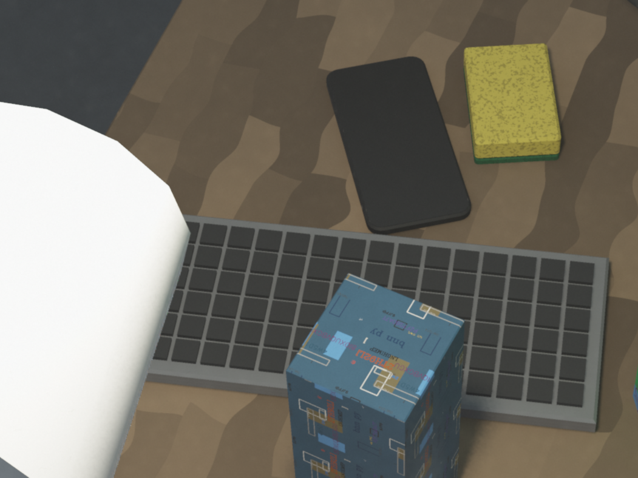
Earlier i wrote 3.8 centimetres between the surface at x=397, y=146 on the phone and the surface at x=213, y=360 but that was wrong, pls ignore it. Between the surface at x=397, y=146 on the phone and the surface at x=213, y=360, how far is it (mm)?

approximately 220 mm

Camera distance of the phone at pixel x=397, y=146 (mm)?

approximately 1328 mm

